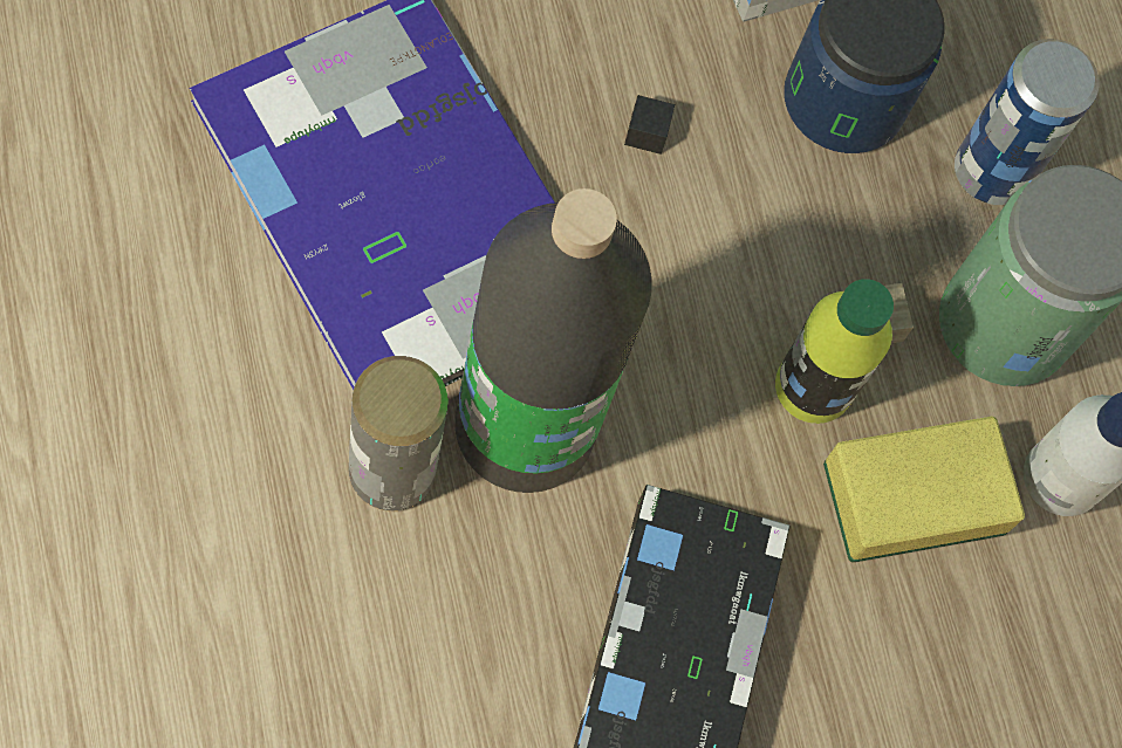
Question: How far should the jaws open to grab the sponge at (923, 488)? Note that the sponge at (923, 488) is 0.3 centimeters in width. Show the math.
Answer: 0.3 centimeters can't be right, so I'll go by the picture.
Depth ≈ 129.9 cm
Edge pixels: (913, 430), (934, 547)
Size in the image = sqrt((934 - 913)^2 + (547 - 430)^2) = 119 px
Focal length ≈ 2140 px
Actual size = depth * size in the image / focal length = 129.9 * 119 / 2140 = 7.2 cm
